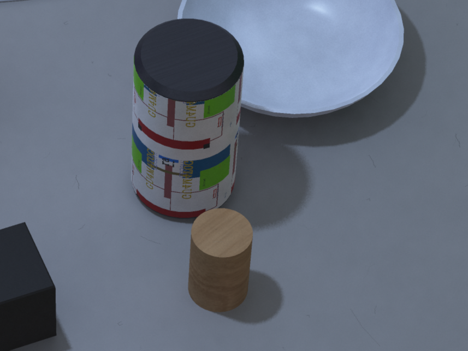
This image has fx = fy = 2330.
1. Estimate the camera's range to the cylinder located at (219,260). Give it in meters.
1.38 m.
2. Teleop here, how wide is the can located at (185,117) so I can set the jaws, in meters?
0.06 m.
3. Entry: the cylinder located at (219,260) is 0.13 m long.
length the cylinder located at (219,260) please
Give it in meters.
0.13 m.
